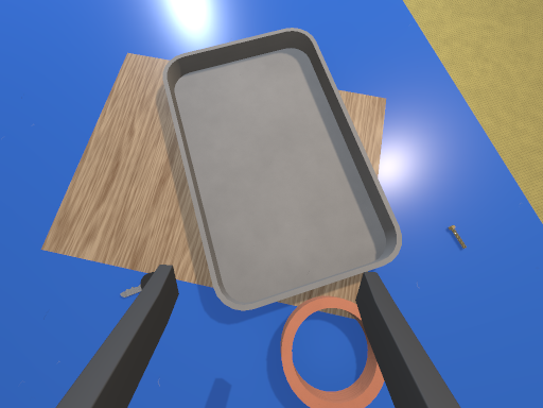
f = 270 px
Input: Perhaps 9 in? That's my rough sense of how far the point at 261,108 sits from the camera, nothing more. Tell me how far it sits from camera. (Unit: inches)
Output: I'd estimate 13 in.
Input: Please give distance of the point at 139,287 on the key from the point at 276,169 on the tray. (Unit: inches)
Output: About 7.5 in, straight-line.
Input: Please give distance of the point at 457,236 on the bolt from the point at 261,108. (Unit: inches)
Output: About 10.4 in apart.
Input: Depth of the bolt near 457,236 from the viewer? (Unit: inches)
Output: Close to 11.3 in.
